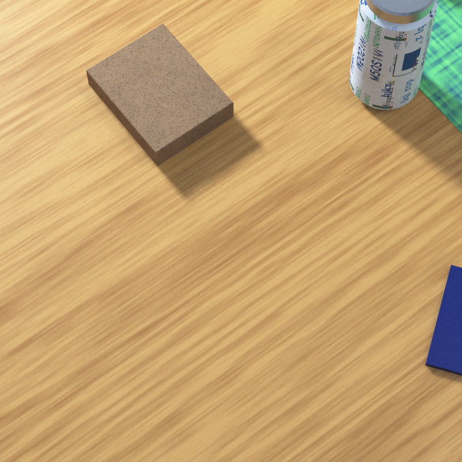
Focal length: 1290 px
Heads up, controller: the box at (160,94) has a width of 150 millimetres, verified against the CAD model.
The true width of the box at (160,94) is 150 millimetres.
